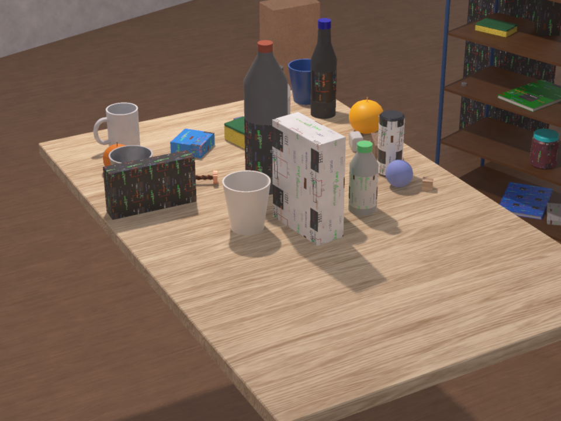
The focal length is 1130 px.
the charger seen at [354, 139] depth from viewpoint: 2.47 m
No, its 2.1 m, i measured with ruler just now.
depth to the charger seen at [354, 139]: 2.1 m
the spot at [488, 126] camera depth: 3.35 m
